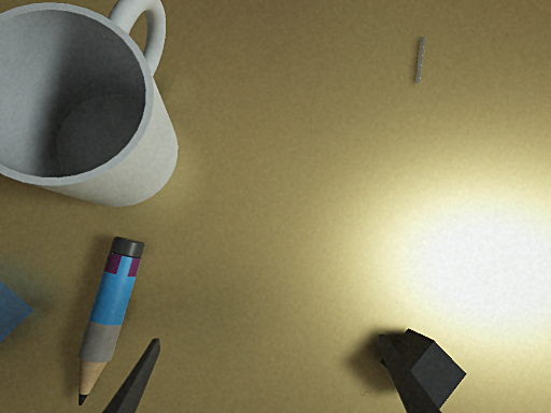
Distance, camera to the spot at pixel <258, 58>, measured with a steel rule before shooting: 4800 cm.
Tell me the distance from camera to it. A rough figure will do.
4800 cm can't be right. It looks like about 24 cm.

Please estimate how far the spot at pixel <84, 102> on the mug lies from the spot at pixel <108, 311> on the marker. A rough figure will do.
13 cm

